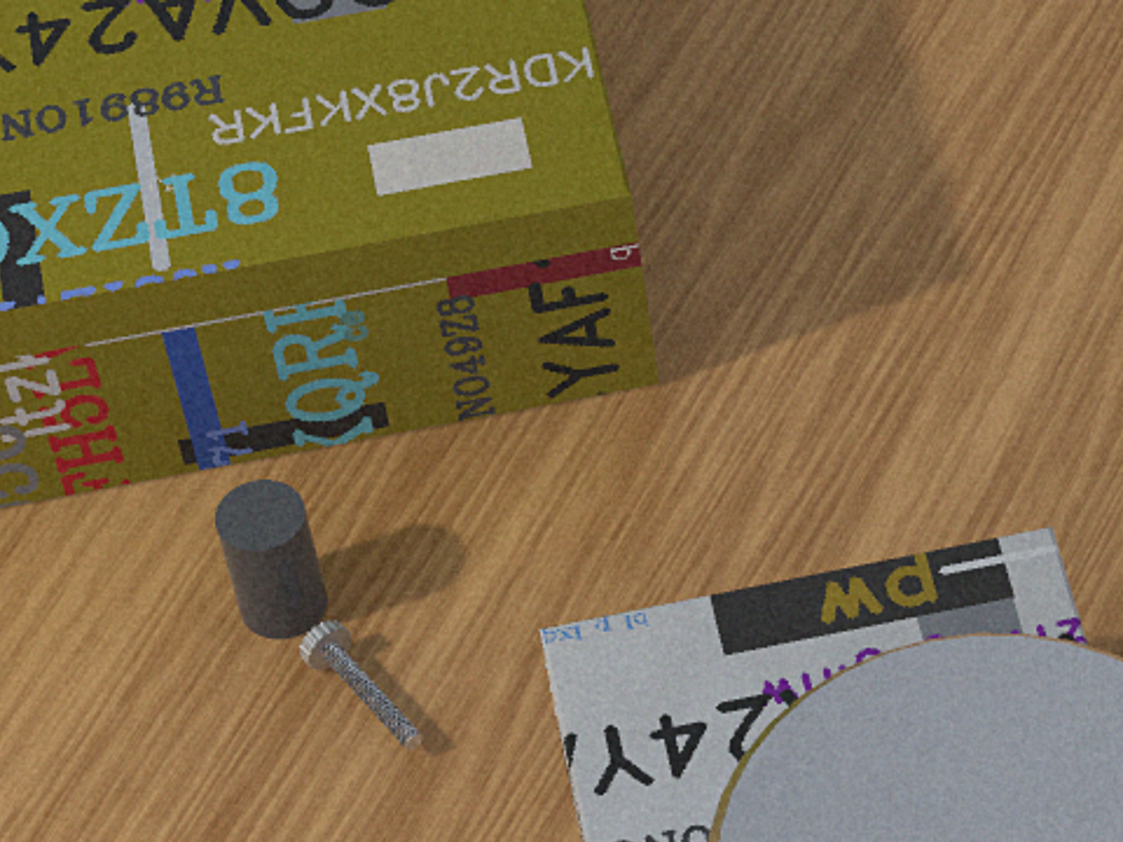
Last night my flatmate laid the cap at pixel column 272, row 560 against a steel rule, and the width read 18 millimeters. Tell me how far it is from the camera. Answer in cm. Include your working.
True size ~ 1.8 cm (your figure)
Opposite edges: (229, 570), (315, 548)
Size in pixels = sqrt((315 - 229)**2 + (570 - 548)**2) = 89 px
Focal length ~ 4730 px
Depth = focal length * true size / size in pixels = 4730 * 1.8 / 89 = 95.7 cm
